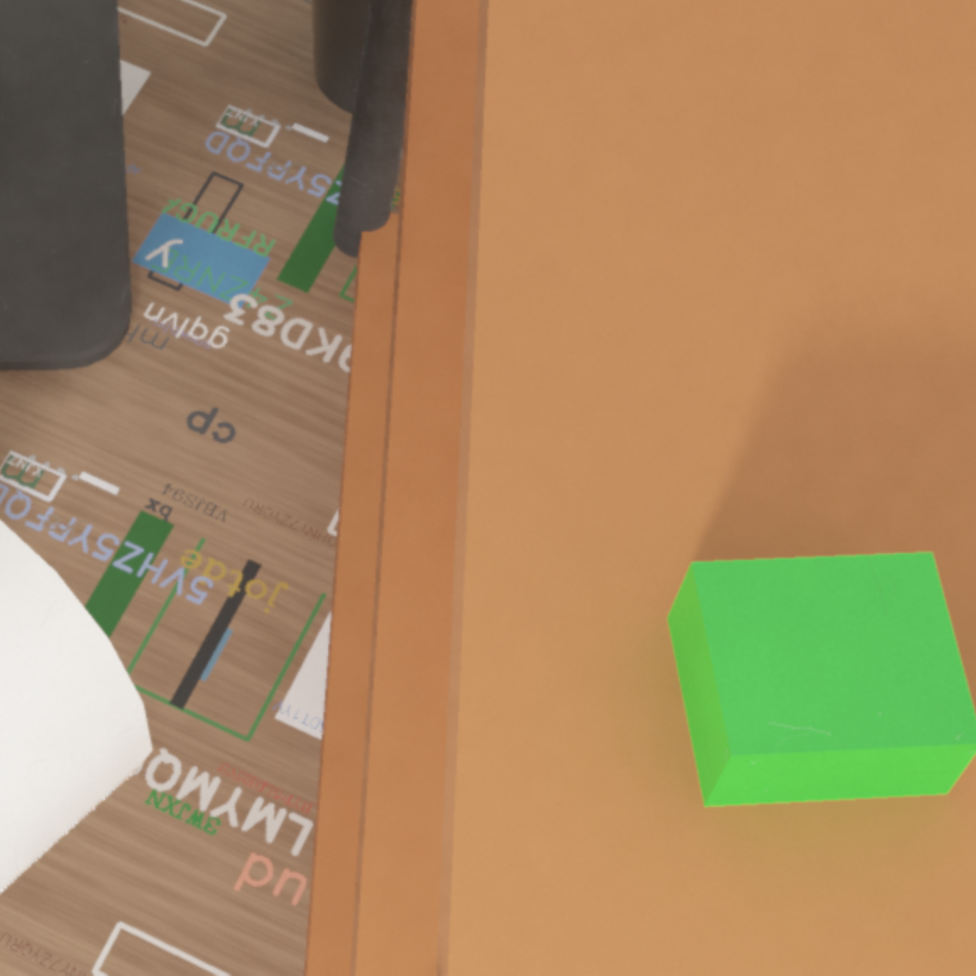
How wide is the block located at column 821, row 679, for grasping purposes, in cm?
4.8
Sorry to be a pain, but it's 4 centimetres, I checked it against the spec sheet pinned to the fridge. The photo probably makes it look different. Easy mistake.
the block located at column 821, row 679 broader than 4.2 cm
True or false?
false
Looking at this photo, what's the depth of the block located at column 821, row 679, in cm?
36.7
